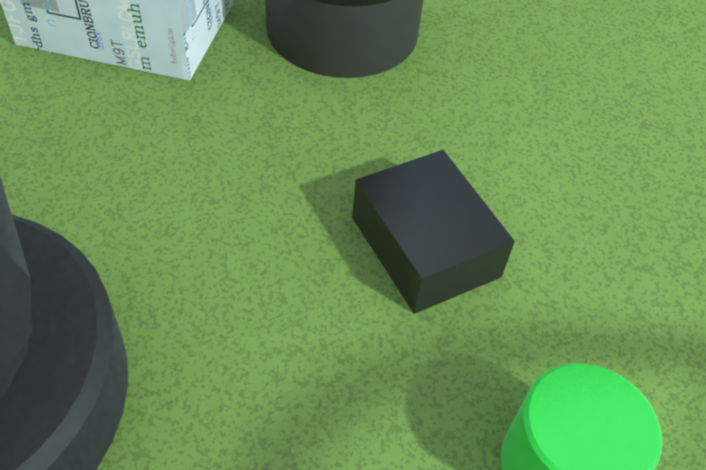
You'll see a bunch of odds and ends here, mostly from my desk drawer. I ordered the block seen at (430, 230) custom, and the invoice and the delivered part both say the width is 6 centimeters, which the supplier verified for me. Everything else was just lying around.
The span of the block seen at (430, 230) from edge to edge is 6 centimeters.
